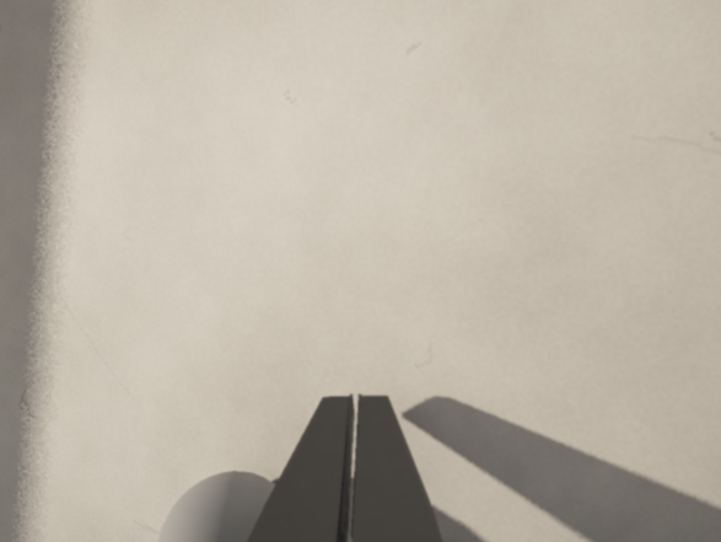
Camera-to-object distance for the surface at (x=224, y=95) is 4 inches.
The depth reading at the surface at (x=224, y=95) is 4 inches.
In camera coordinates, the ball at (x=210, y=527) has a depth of 4 inches.
